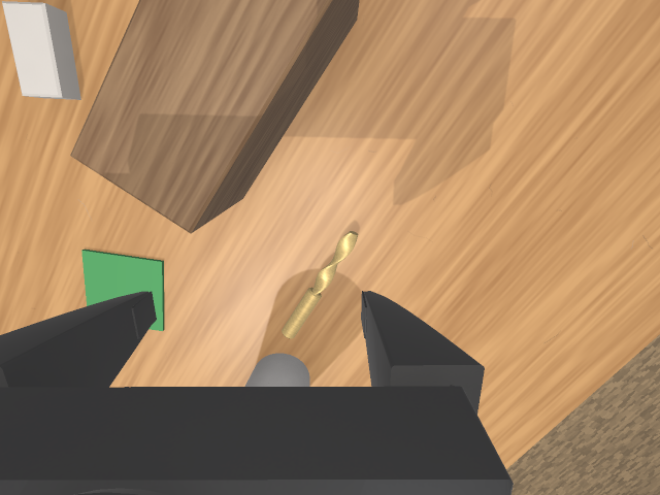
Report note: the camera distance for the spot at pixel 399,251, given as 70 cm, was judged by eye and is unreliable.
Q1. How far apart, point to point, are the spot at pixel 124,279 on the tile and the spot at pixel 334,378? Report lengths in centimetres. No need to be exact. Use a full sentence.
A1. The distance from the spot at pixel 124,279 on the tile to the spot at pixel 334,378 is 18 cm.

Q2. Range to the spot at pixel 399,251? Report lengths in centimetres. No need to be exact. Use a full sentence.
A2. In camera coordinates, the spot at pixel 399,251 has a depth of 25 cm.

